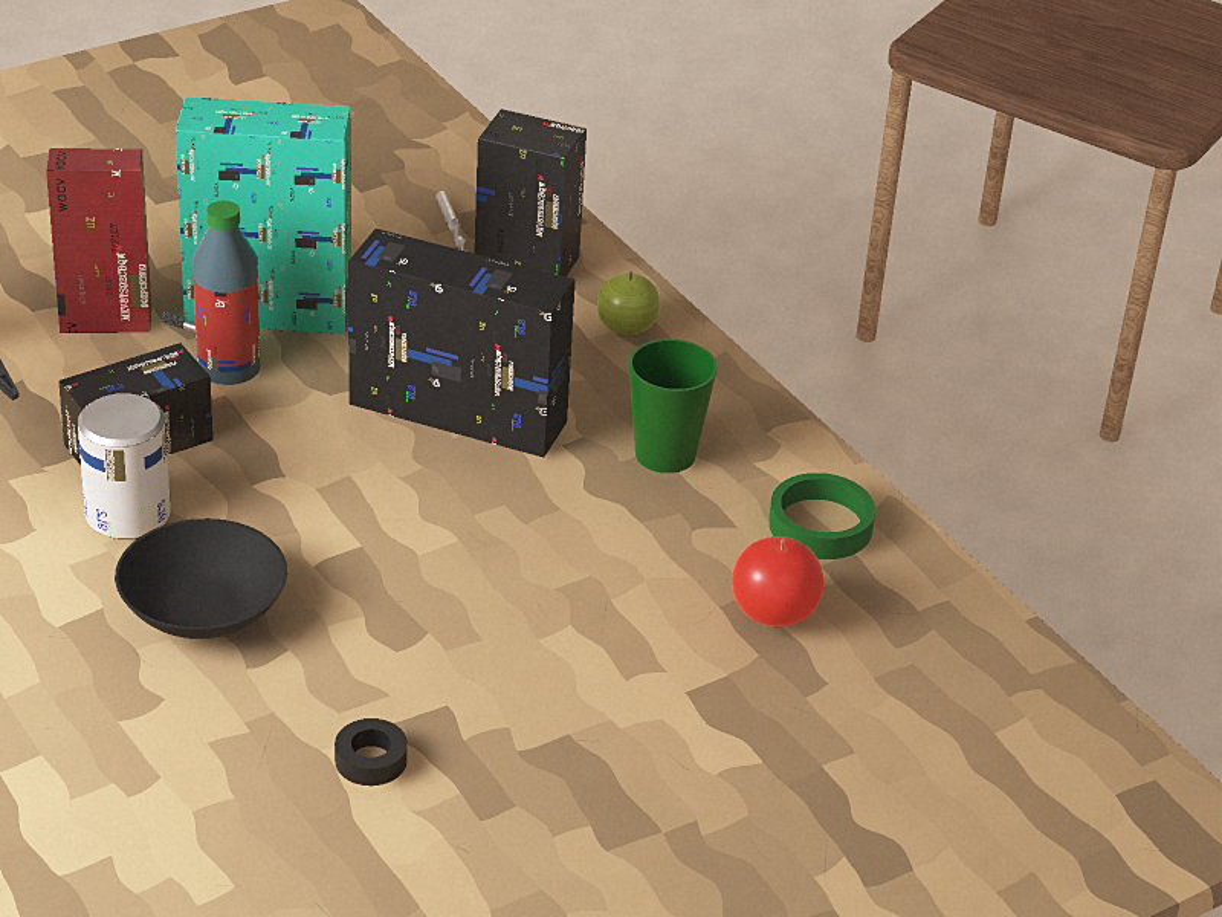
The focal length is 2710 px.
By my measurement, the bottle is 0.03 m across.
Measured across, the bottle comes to 0.03 m.
